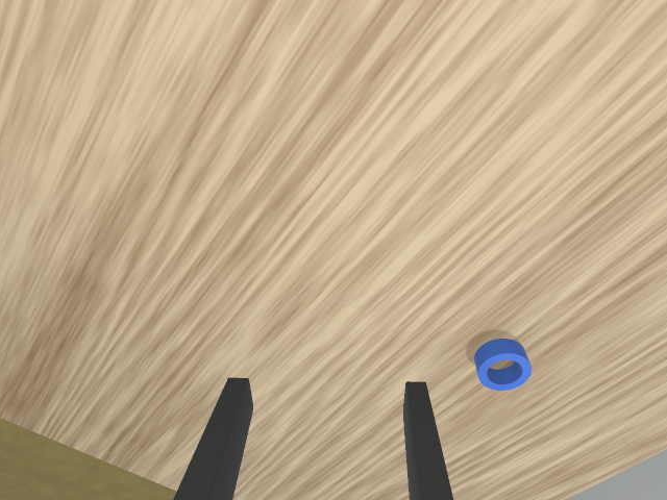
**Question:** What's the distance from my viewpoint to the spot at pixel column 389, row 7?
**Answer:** The depth of the spot at pixel column 389, row 7 is 268 mm.

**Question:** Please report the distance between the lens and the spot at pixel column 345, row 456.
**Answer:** The spot at pixel column 345, row 456 has a depth from the camera of 509 mm.

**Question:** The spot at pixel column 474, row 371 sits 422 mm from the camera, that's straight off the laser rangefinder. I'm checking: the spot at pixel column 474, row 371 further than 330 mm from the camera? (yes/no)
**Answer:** yes

